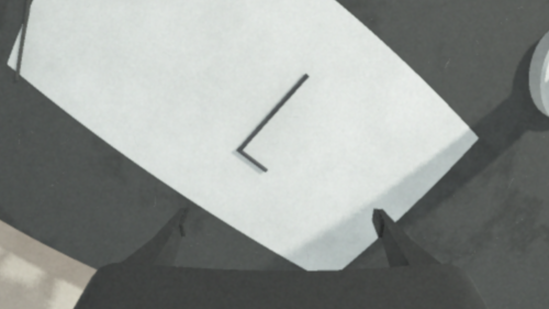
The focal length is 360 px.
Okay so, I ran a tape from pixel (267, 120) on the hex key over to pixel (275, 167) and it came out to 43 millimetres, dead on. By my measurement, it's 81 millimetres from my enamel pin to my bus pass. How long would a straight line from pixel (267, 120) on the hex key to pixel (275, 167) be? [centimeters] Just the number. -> 4.3
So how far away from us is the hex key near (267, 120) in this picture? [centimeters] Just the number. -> 27.5
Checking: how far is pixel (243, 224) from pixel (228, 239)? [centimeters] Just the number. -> 2.3
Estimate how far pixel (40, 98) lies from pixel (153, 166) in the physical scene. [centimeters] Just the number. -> 12.1
